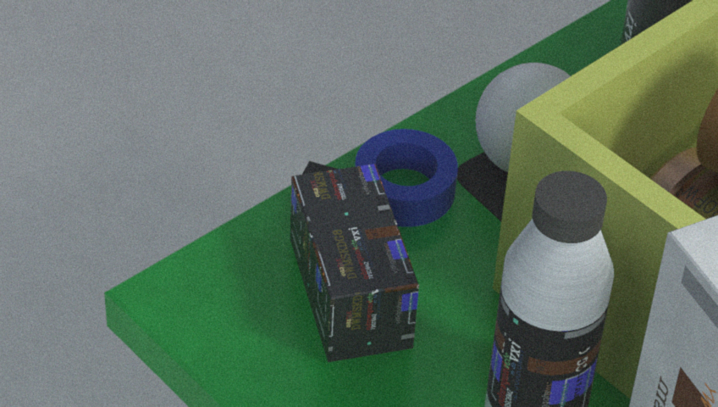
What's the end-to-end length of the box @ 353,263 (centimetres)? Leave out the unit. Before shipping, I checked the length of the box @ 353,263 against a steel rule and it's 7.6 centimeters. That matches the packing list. 7.6
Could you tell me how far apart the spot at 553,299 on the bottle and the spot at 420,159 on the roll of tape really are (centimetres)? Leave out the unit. 17
